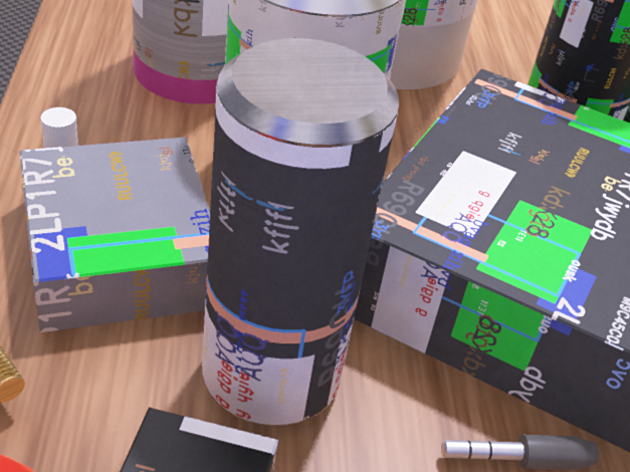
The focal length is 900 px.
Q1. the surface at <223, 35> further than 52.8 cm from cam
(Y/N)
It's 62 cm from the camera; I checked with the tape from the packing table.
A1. Y

